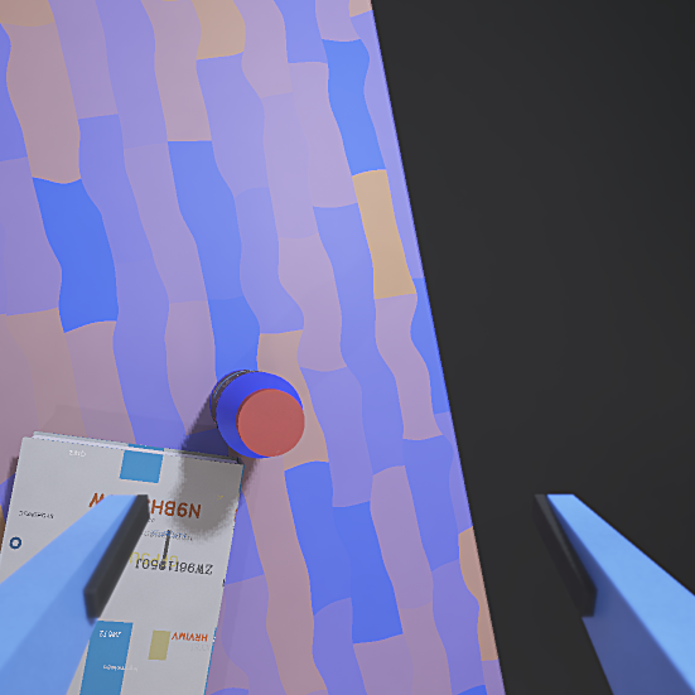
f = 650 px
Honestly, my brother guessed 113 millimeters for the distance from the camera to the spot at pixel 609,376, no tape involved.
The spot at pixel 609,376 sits 1244 millimeters from the camera.
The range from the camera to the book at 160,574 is 374 millimeters.
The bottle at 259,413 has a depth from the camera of 290 millimeters.
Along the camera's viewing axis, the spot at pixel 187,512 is 378 millimeters out.
